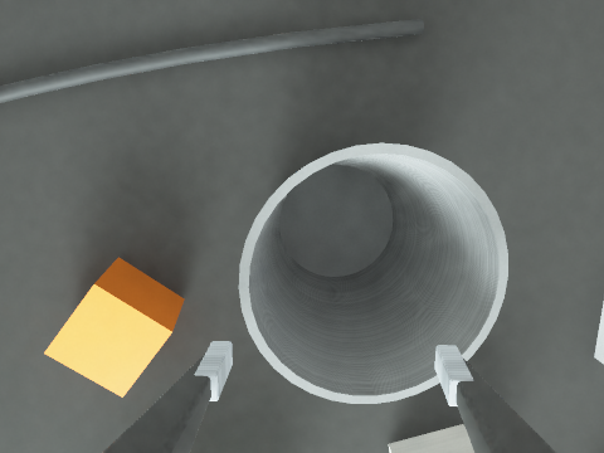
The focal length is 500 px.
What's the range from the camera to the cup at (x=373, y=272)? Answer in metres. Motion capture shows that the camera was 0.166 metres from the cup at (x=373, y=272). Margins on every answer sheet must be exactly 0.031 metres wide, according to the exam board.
0.166 metres
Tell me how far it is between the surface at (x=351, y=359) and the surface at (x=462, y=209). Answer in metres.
0.047 metres
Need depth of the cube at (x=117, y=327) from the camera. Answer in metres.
0.145 metres
